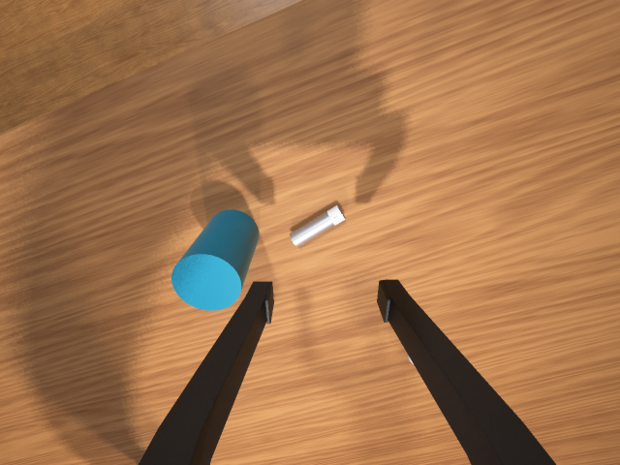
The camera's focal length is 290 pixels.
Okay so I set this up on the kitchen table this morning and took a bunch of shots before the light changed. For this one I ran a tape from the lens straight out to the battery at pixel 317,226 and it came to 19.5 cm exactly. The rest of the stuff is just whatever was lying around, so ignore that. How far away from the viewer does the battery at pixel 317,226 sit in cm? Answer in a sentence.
The battery at pixel 317,226 is at a depth of 19.5 cm.

